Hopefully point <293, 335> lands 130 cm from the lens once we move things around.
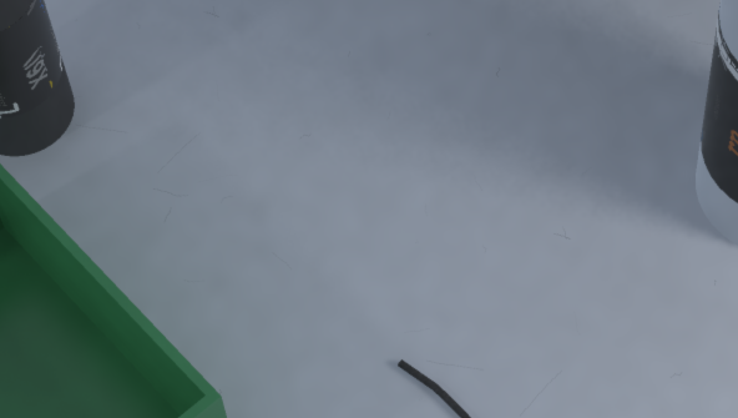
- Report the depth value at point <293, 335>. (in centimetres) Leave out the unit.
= 115.7
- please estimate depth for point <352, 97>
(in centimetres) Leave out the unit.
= 122.6
